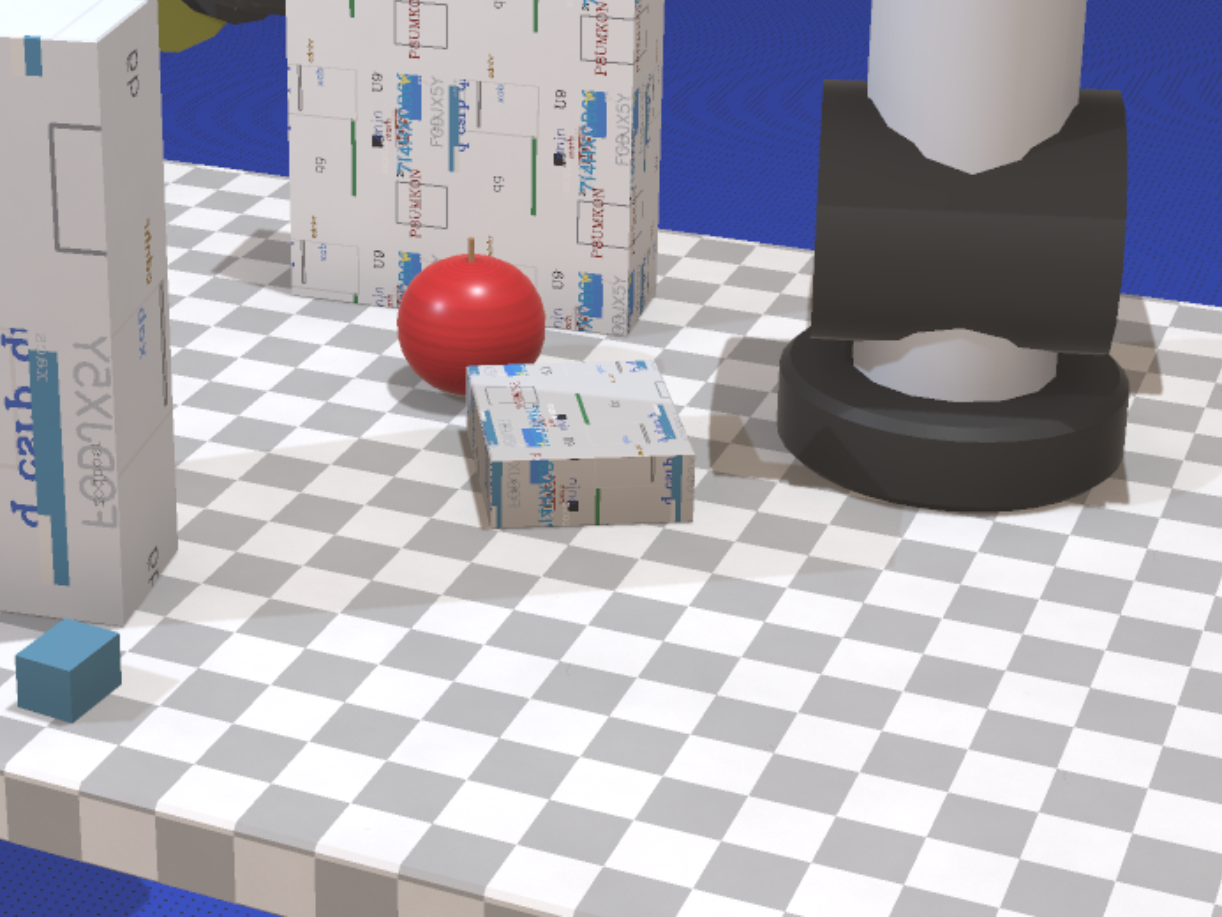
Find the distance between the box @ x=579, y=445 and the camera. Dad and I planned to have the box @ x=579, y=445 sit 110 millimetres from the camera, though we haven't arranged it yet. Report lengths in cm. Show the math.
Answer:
Physical span ≈ 8.2 cm
Endpoints: (472, 447), (688, 440)
Span in pixels = √((688 - 472)² + (447 - 440)²) = 216 px
Focal length ≈ 2690 px
Distance = focal length · physical span / span in pixels = 2690 · 8.2 / 216 = 102.1 cm
